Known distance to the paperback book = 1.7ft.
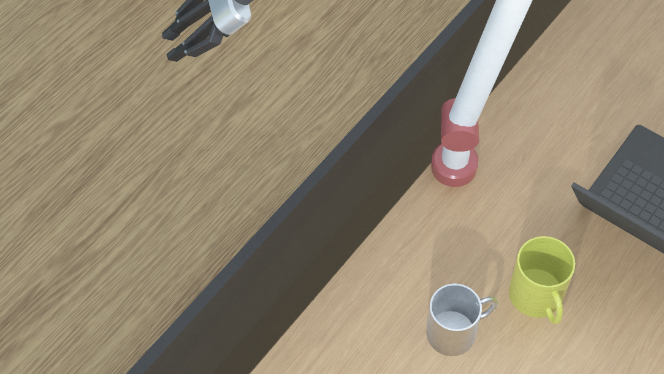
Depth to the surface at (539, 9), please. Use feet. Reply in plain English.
I'd say 7.3ft.
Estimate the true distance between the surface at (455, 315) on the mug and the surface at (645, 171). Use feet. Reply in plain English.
Roughly 1.5ft.
